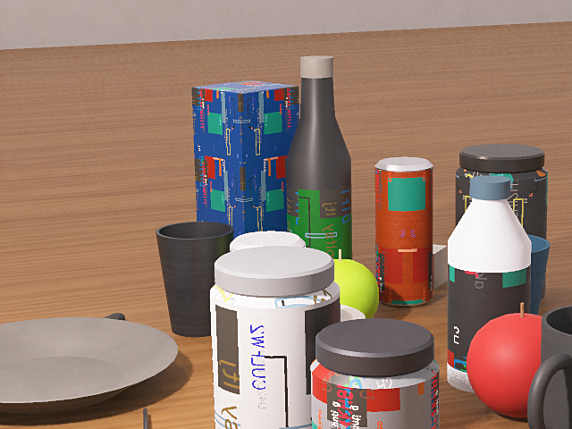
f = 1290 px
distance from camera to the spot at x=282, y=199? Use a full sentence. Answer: The spot at x=282, y=199 has a depth from the camera of 121.5 centimetres.
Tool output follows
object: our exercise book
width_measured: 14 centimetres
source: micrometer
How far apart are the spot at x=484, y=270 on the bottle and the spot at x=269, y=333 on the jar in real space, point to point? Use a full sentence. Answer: Measured point to point, the spot at x=484, y=270 on the bottle and the spot at x=269, y=333 on the jar are 22.6 centimetres apart.
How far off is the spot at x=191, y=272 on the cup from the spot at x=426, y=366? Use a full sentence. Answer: The direct distance between the spot at x=191, y=272 on the cup and the spot at x=426, y=366 works out to 38.2 centimetres.
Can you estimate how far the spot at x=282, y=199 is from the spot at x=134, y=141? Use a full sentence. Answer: A string stretched from the spot at x=134, y=141 to the spot at x=282, y=199 would measure 99.4 centimetres.
